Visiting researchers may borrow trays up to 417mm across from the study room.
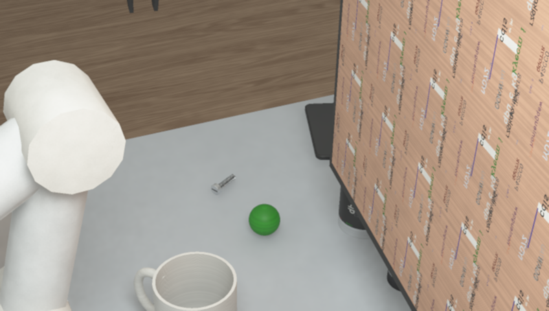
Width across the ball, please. ~38mm
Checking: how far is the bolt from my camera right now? ~1119mm
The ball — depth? ~1026mm
